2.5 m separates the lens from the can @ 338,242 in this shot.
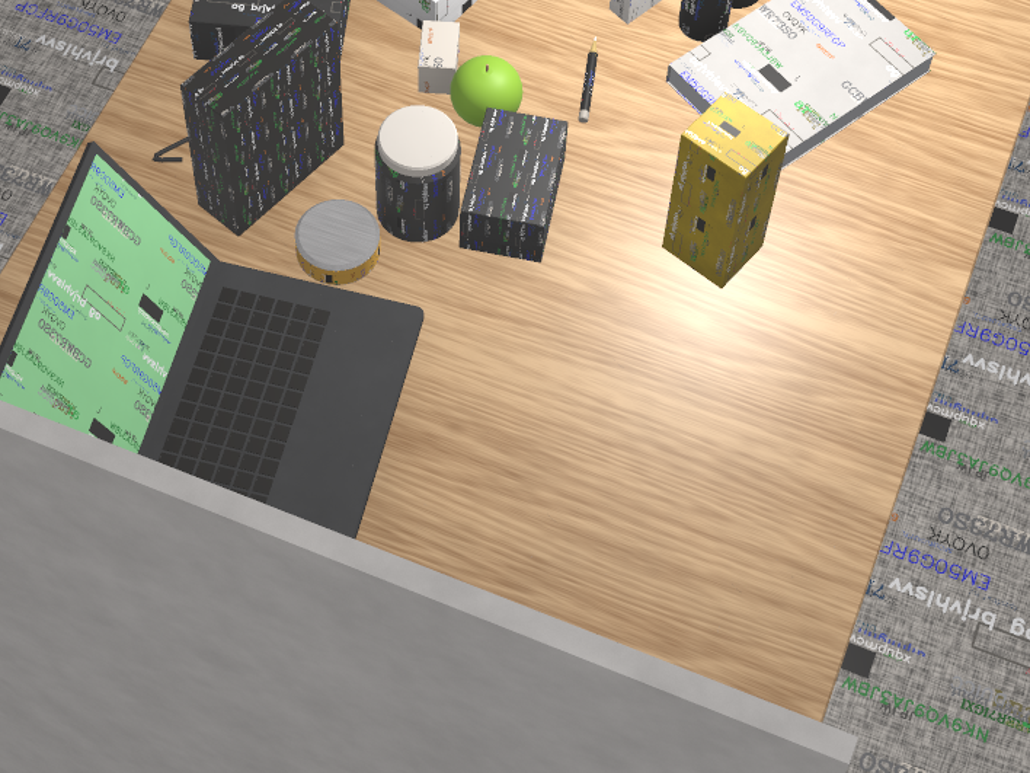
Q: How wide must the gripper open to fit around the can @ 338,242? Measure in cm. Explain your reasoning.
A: Depth = 250.0 cm (from the question)
Endpoints: (296, 242), (378, 242)
Span in pixels = 378 - 296 = 82 px
Focal length ≈ 2160 px
Physical span = depth * span in pixels / focal length = 250.0 * 82 / 2160 = 9.5 cm
